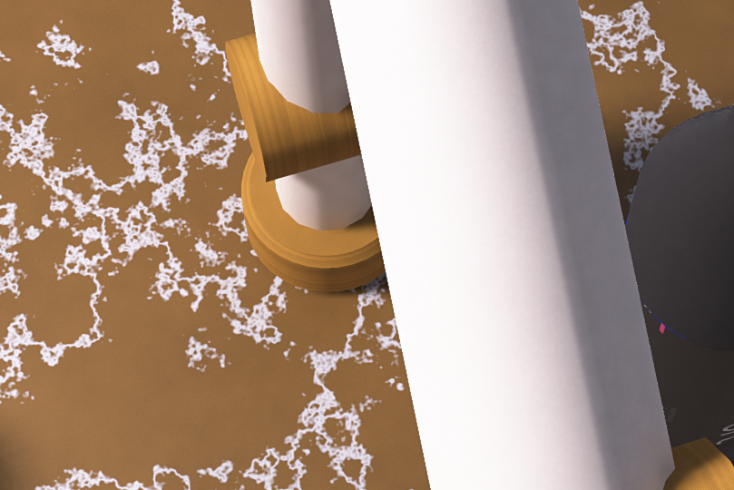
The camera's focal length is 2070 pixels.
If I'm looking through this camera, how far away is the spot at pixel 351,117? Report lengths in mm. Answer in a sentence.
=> It's 766 millimetres away.
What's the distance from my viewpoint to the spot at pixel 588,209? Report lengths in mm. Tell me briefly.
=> Looks like 344 millimetres.
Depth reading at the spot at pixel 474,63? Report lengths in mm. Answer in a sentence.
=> The spot at pixel 474,63 sits about 339 millimetres away.
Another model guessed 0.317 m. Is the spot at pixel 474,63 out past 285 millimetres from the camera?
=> yes
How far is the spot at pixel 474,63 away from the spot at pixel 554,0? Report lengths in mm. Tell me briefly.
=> Somewhere around 19 millimetres.
